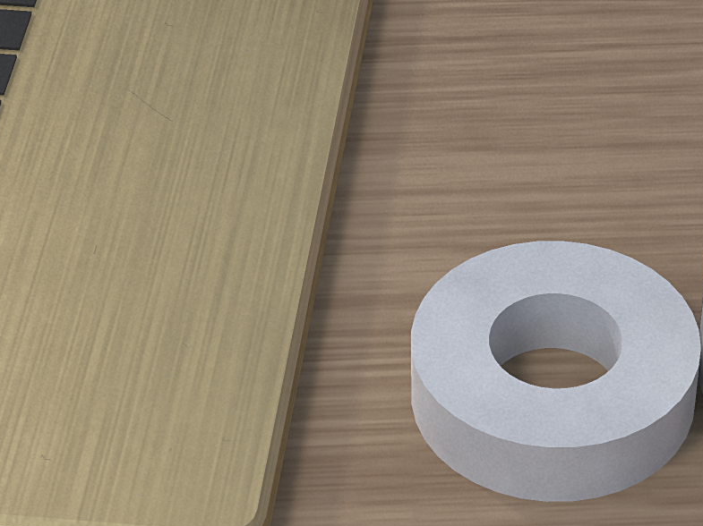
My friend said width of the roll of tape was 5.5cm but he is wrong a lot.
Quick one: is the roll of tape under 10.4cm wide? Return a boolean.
True
